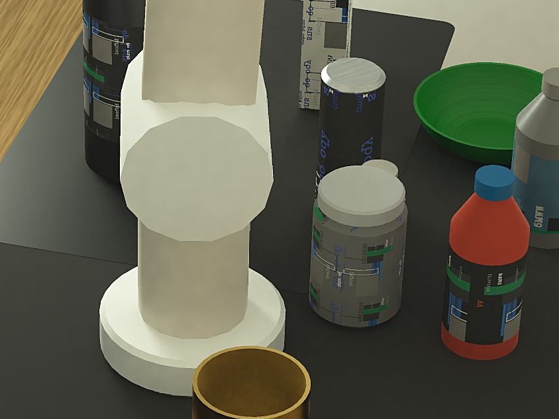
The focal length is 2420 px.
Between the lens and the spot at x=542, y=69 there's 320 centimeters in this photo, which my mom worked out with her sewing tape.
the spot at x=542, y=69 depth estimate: 320 centimeters
